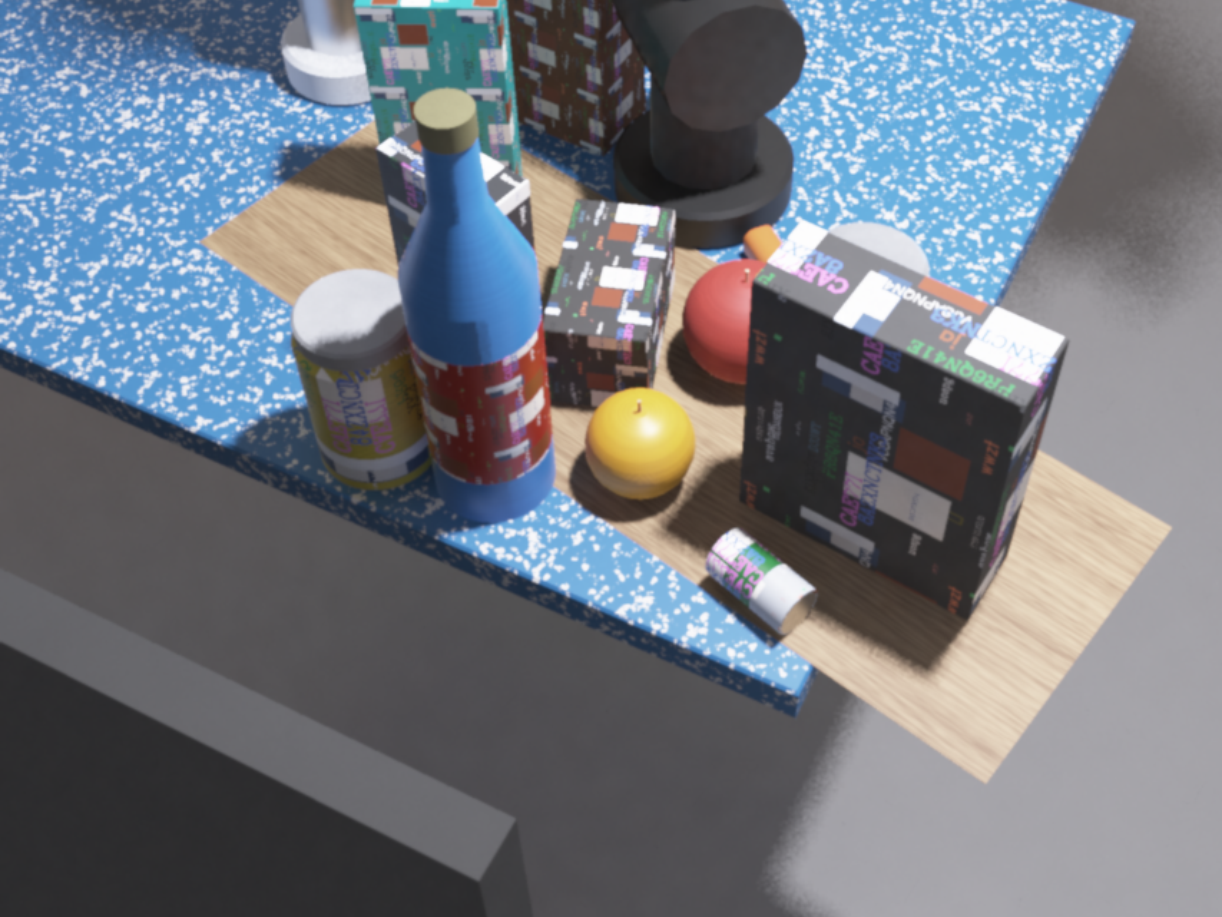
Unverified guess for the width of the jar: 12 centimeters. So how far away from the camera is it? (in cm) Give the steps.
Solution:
Actual size: about 6.5 cm
Edges: (304, 391), (412, 371)
Apparent size = sqrt((412 - 304)^2 + (391 - 371)^2) = 110 px
Focal length: about 1590 px
Distance from the camera = focal length * actual size / apparent size = 1590 * 6.5 / 110 = 94.0 cm
